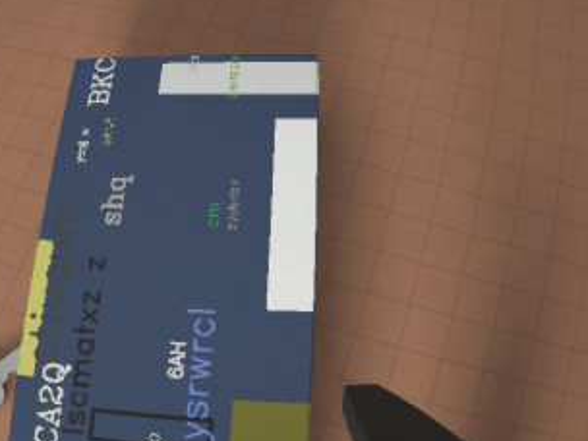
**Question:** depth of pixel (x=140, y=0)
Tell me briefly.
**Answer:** 0.268 m from the camera.

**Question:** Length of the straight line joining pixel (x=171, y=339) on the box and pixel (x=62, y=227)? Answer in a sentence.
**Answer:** I get 0.05 m.

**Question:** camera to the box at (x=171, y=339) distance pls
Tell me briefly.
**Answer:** About 0.173 m from the camera.

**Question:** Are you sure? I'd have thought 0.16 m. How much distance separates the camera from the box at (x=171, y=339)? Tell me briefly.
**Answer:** About 0.173 m.

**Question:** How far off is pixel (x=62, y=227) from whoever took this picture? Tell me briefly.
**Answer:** 0.186 m.

